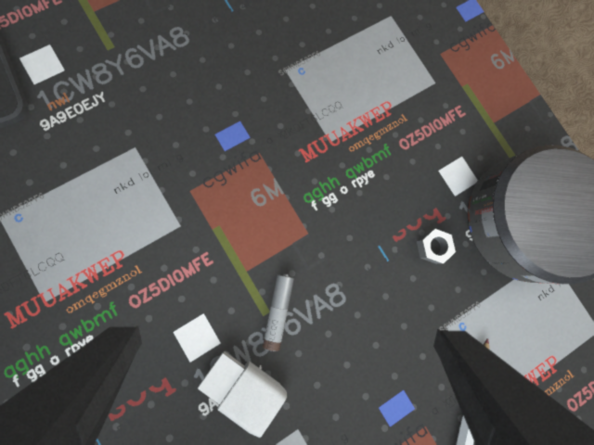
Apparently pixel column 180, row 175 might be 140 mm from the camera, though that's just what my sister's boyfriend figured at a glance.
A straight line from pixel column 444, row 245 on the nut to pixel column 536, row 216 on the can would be 53 mm long.
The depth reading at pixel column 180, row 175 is 219 mm.
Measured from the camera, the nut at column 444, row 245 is 222 mm away.
